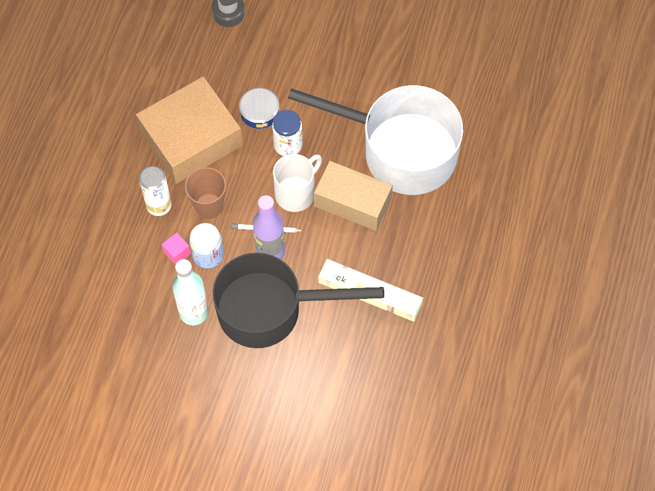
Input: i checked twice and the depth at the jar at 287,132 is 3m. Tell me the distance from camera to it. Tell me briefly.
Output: 3m from the camera.
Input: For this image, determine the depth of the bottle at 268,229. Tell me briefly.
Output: 2.86m.
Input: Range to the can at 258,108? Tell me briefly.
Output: 3.1m.
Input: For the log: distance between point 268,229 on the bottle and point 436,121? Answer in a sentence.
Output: I get 0.48m.
